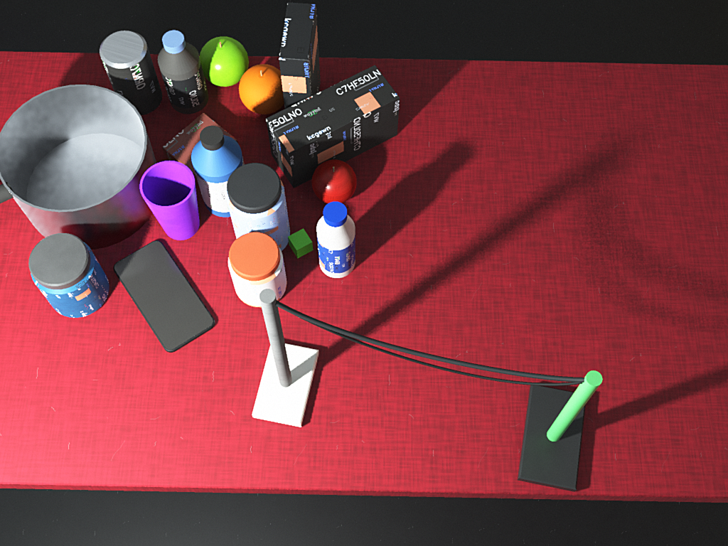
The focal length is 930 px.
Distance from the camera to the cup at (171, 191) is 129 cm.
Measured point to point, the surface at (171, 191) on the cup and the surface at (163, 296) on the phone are 15 cm apart.
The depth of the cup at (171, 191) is 129 cm.
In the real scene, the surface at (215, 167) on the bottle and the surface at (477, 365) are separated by 45 cm, point to point.
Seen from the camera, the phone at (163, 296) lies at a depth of 127 cm.
